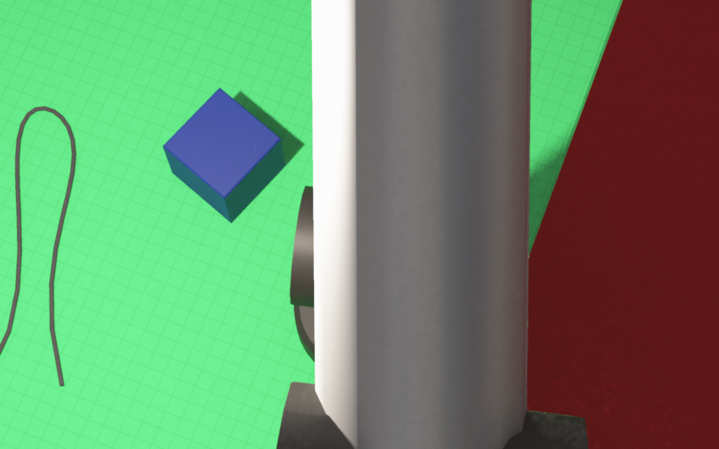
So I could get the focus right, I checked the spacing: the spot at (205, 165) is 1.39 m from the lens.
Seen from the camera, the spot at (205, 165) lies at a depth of 1.39 m.
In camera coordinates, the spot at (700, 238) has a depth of 2.752 m.
